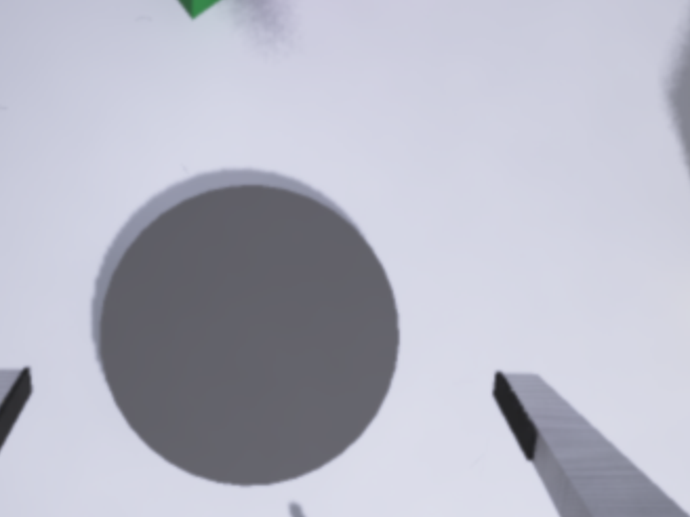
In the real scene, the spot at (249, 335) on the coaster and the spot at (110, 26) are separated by 105 millimeters, point to point.
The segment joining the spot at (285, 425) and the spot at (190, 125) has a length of 97 millimeters.
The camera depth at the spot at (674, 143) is 270 millimeters.
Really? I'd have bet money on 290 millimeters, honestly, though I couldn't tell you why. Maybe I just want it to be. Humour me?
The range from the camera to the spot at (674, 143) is 270 millimeters.
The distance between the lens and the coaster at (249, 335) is 236 millimeters.
